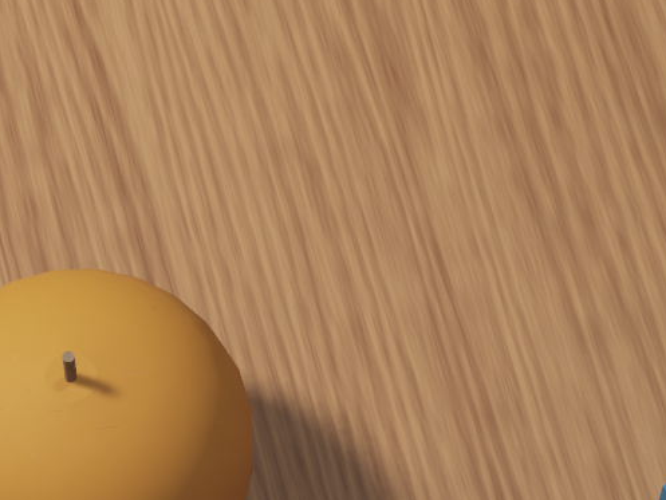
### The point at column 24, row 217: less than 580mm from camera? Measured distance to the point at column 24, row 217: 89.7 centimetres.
No

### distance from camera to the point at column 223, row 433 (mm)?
804

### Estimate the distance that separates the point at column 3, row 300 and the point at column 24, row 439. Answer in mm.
40

